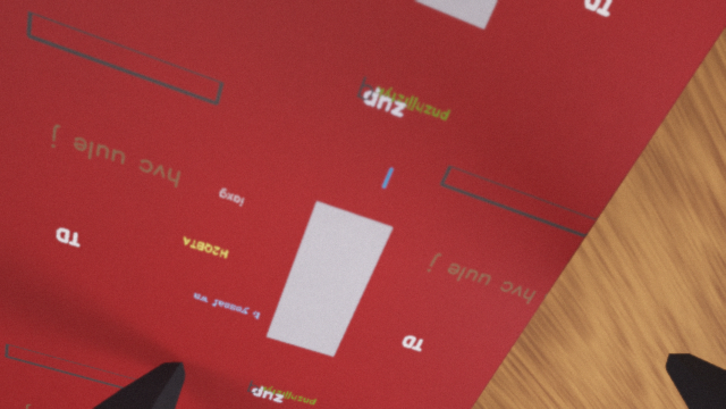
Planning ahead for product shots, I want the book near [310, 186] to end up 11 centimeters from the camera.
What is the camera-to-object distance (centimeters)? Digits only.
8.8

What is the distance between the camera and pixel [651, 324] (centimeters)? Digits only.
12.8

